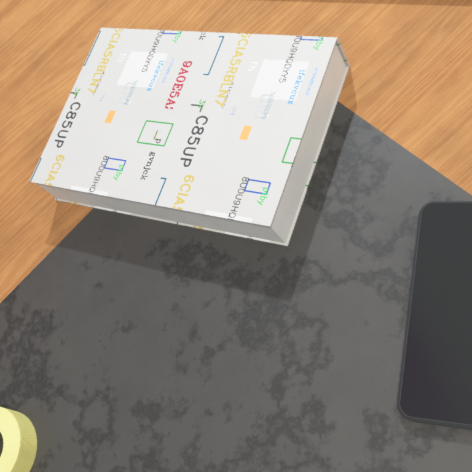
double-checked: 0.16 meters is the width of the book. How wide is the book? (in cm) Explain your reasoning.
Actual span ≈ 16.0 cm (from the question)
No estimate is needed, so the answer is 16.0 cm.
